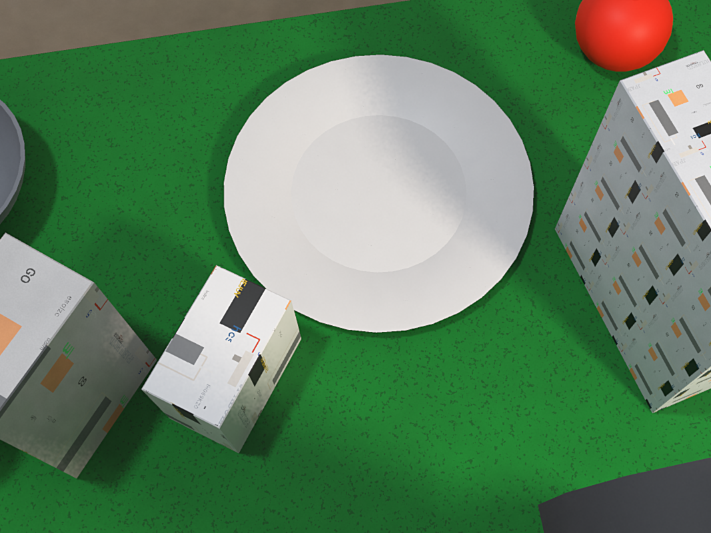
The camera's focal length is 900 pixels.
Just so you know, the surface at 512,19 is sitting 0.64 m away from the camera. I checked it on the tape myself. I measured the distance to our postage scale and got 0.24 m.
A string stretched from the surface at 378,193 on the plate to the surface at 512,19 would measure 0.169 m.
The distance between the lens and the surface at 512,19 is 0.64 m.
